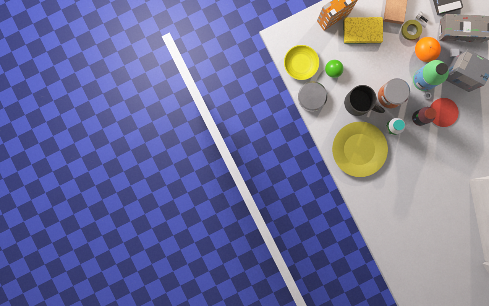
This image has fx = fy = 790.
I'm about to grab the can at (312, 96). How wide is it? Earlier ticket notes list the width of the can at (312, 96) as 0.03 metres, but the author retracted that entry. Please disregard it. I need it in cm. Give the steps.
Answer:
Depth: about 228.5 cm
Edge pixels: (297, 96), (327, 96)
Span in pixels = 327 - 297 = 30 px
Physical span = depth * span in pixels / focal length = 228.5 * 30 / 790 = 8.7 cm
